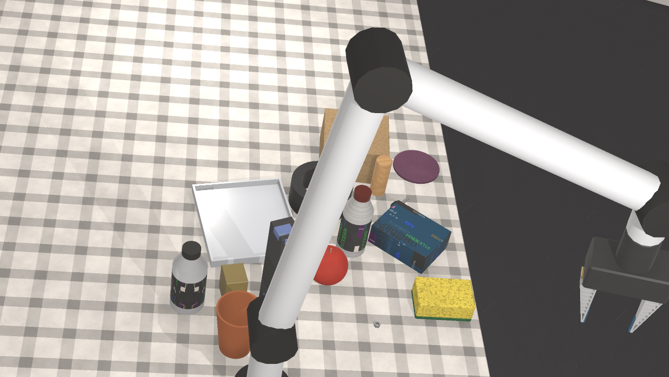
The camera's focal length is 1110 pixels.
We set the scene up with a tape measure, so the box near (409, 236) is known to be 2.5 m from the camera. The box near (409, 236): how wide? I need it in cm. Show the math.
Distance from the camera ≈ 250.0 cm (as stated)
Edges: (379, 217), (439, 254)
Span in pixels = √((439 − 379)² + (254 − 217)²) = 70 px
Physical span = distance from the camera × span in pixels / focal length = 250.0 × 70 / 1110 = 15.8 cm
